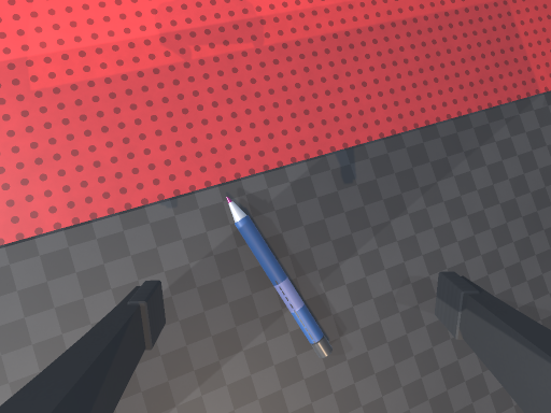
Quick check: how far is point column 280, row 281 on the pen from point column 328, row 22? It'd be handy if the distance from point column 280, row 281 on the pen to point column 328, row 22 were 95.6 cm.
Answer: About 101.2 cm apart.
